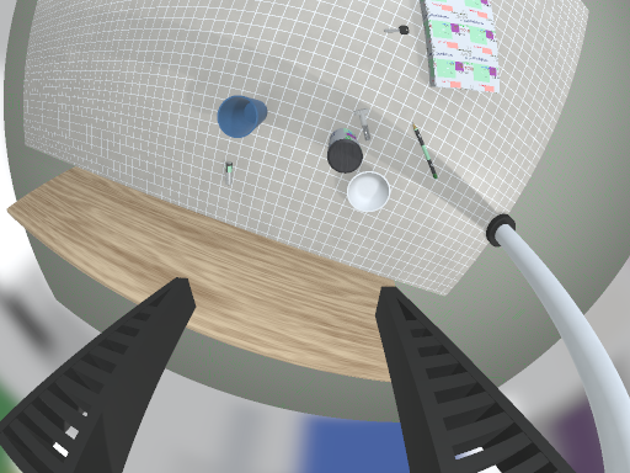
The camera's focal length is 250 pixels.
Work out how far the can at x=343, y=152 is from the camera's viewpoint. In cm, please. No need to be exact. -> Close to 34 centimeters.
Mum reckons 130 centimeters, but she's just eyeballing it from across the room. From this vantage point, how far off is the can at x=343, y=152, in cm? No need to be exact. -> It's about 34 centimeters away.
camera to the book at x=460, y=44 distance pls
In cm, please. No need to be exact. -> That's 30 centimeters.
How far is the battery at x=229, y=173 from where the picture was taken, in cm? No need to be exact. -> Around 50 centimeters.
